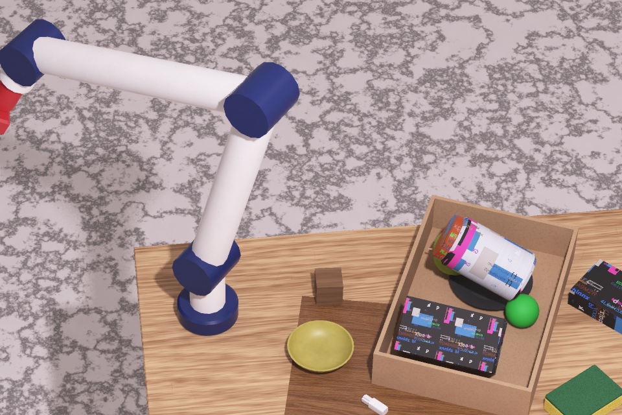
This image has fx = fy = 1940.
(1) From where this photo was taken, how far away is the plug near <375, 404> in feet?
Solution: Its depth is about 10 ft.
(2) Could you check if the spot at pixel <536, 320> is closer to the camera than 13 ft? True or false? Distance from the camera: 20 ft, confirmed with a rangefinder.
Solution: False
